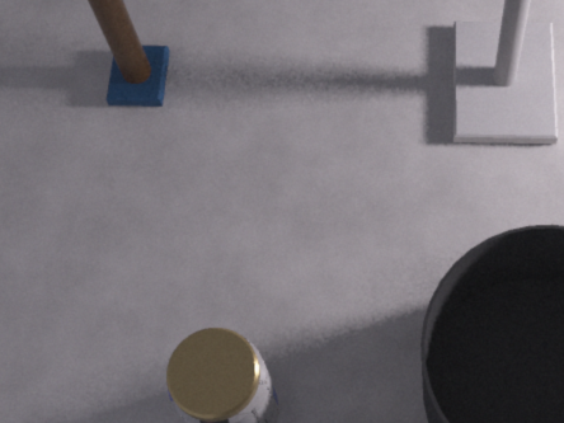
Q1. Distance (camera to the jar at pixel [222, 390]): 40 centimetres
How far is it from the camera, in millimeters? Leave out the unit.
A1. 400

